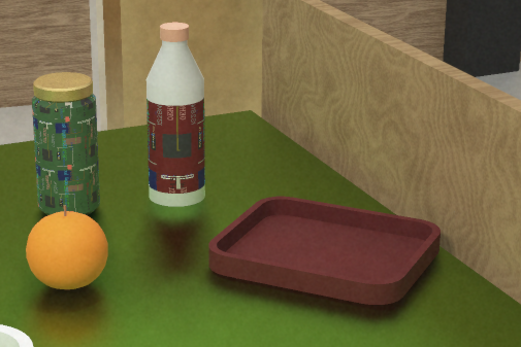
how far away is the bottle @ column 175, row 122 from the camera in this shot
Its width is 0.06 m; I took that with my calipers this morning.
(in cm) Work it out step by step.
Real size: about 6.0 cm (from the question)
Opposite edges: (147, 115), (203, 114)
Size in pixels = sqrt((203 - 147)^2 + (115 - 114)^2) = 56 px
Focal length: about 1380 px
Depth = focal length * real size / size in pixels = 1380 * 6.0 / 56 = 147.9 cm
